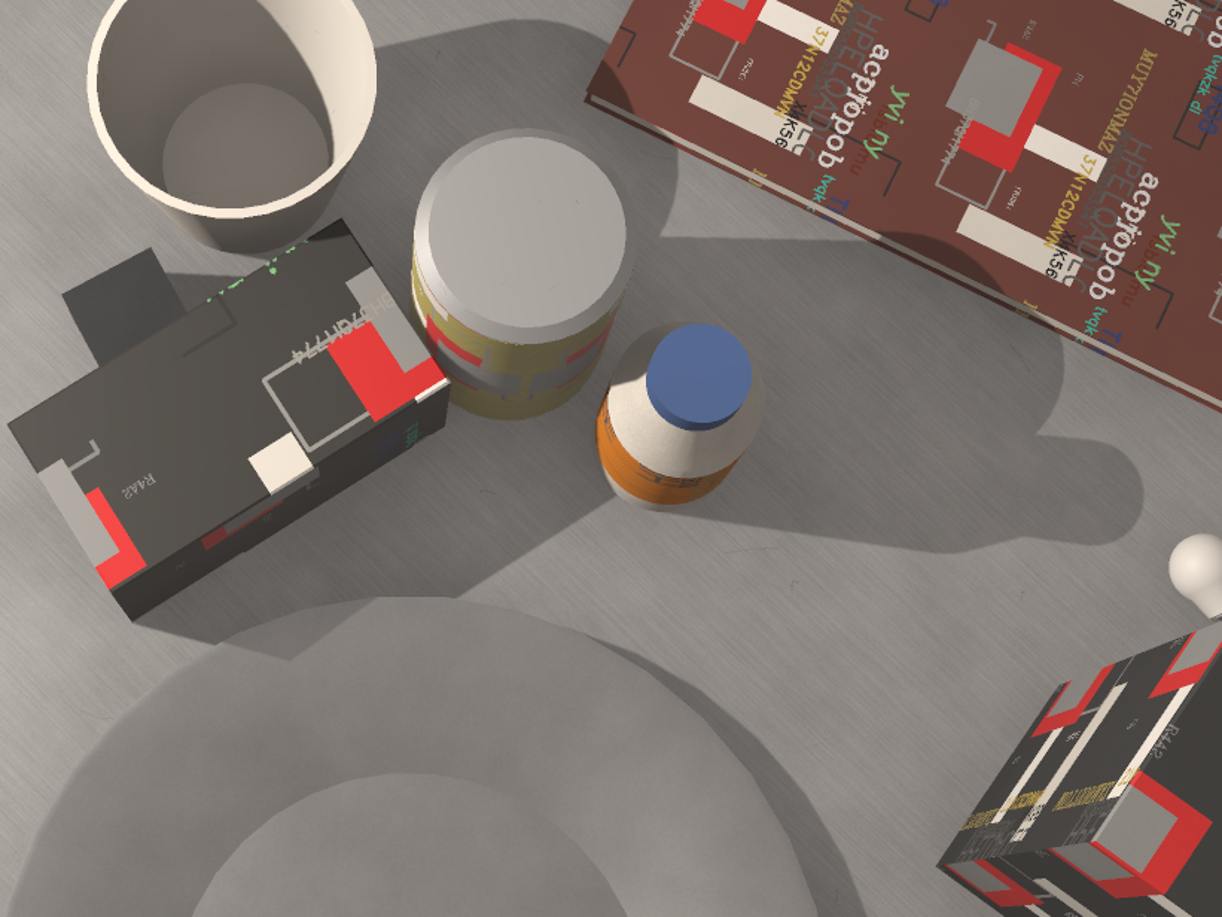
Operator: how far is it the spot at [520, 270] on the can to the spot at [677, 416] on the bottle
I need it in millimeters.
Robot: 63mm
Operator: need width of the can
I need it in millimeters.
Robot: 63mm
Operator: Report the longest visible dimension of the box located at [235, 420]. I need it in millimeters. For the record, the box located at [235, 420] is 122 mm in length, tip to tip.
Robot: 122mm
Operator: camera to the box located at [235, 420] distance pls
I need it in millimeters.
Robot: 818mm
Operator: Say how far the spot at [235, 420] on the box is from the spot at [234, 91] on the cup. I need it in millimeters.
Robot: 146mm
